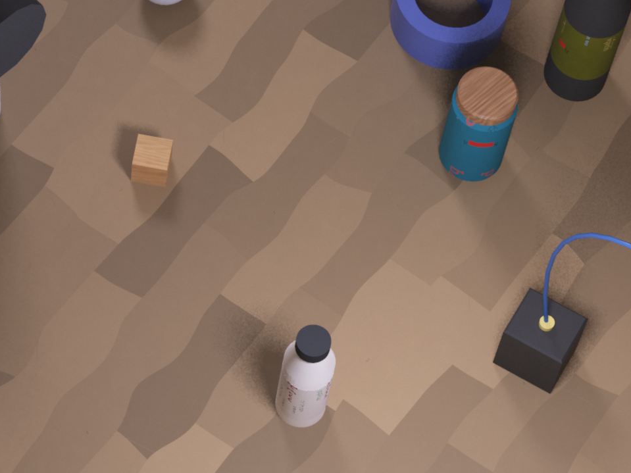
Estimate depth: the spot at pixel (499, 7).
2.61 metres.
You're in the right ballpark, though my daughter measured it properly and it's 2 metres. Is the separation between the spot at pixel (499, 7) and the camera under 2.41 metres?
Yes.
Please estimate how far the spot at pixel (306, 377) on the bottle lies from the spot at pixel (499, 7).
0.35 metres.
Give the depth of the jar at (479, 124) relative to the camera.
1.9 metres.
